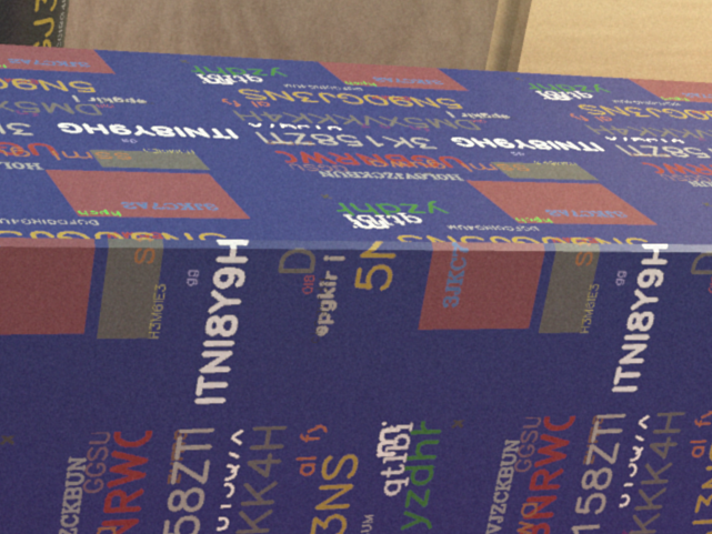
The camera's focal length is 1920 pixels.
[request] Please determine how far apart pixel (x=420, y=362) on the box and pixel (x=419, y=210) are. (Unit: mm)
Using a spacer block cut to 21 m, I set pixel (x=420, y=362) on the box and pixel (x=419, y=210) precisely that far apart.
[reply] About 21 millimetres, going by the photo. Is 21 m a typo?
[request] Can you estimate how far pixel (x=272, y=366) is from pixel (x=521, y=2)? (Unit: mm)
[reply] roughly 158 millimetres
